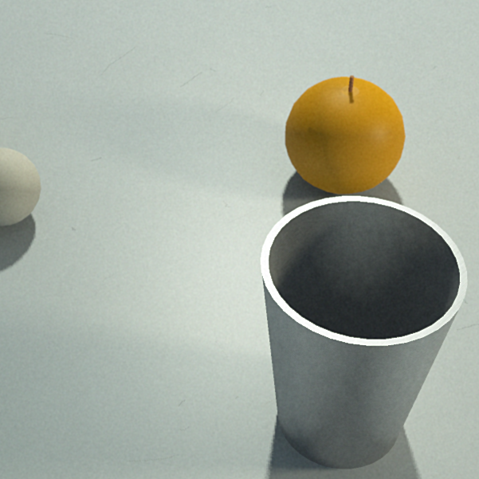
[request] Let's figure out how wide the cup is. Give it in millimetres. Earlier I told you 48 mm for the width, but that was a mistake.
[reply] 78
